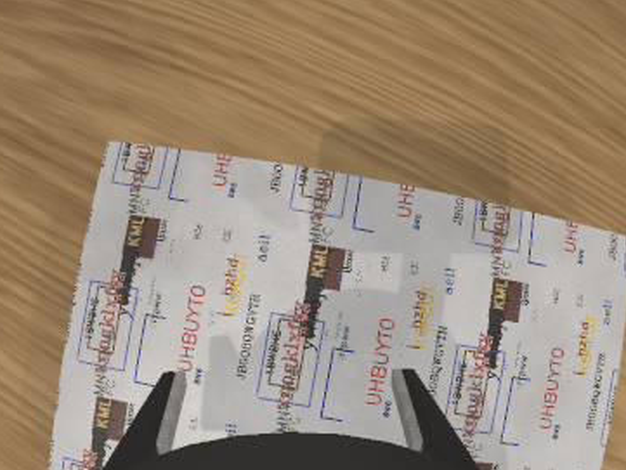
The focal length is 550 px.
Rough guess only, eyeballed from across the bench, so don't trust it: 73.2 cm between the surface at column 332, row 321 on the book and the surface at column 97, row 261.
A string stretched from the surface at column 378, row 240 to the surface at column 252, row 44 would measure 10.5 cm.
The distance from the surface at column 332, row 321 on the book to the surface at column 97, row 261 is 8.5 cm.
